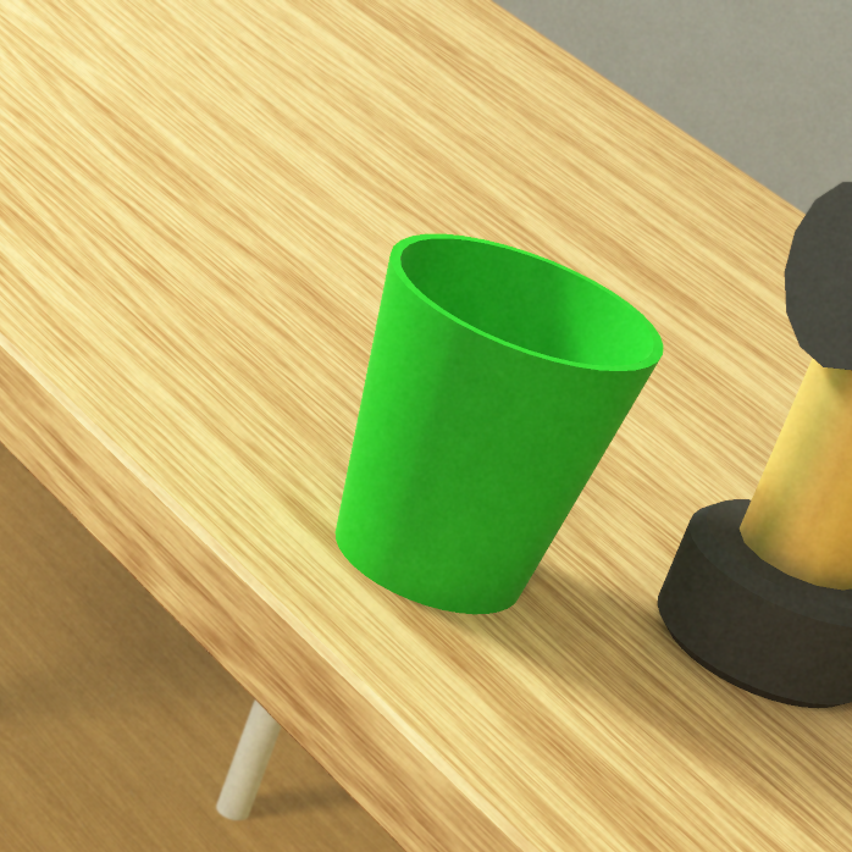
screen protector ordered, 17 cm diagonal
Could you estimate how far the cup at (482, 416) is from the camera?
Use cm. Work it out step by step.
Physical size: about 7.0 cm
Edges: (360, 404), (603, 452)
Apparent size = sqrt((603 - 360)^2 + (452 - 404)^2) = 248 px
Focal length: about 2780 px
Depth = focal length * physical size / apparent size = 2780 * 7.0 / 248 = 78.5 cm
